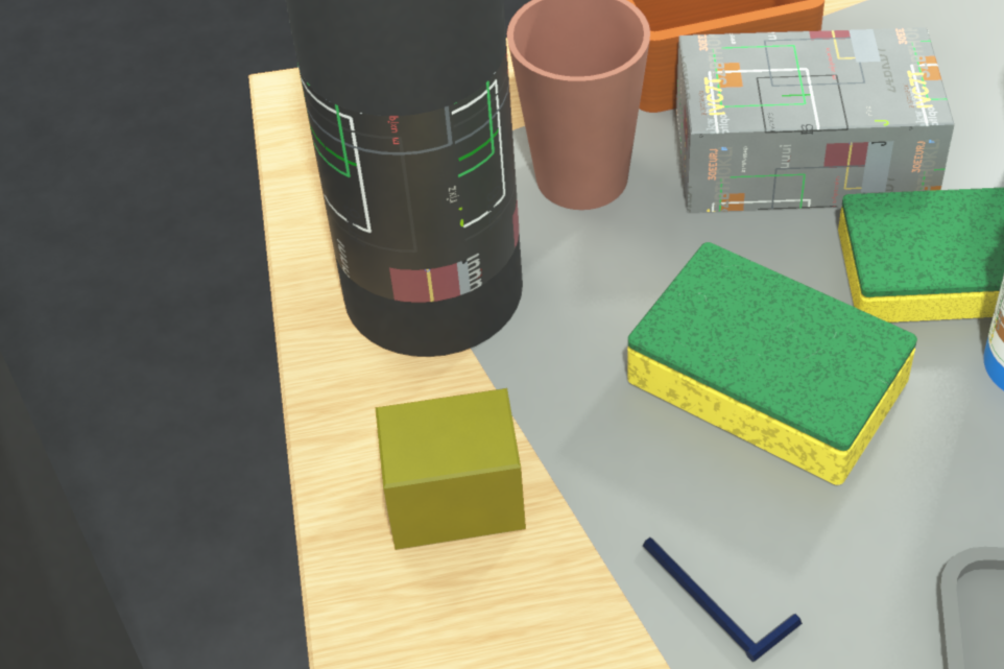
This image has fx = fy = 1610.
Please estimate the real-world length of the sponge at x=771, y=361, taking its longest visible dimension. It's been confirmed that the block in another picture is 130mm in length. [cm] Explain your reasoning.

Distance ~ 72.9 cm
Edge pixels: (657, 301), (886, 415)
Size in the image = sqrt((886 - 657)**2 + (415 - 301)**2) = 256 px
Real size = distance * size in the image / focal length = 72.9 * 256 / 1610 = 11.6 cm
